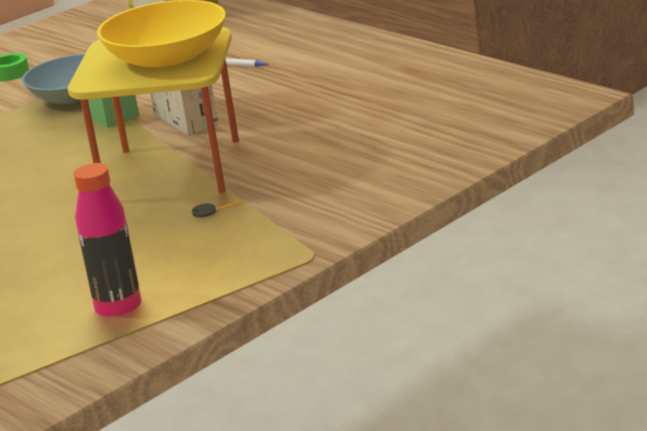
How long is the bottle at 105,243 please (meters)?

~0.14 m.

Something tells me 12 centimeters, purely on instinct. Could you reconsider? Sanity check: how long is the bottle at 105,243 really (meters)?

~0.14 m.

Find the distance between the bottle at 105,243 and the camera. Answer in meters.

~1.44 m.

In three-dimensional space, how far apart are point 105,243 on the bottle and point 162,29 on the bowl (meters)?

~0.35 m.

